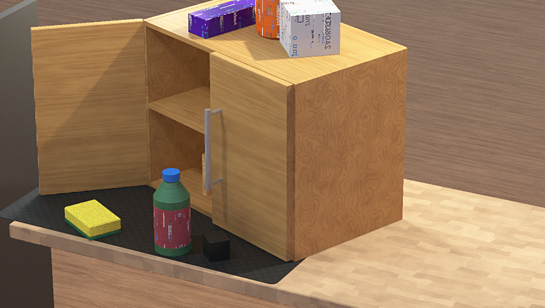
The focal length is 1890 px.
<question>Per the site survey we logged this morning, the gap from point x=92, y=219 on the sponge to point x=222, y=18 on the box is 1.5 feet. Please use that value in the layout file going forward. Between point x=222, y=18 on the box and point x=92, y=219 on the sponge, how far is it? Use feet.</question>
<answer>1.5</answer>
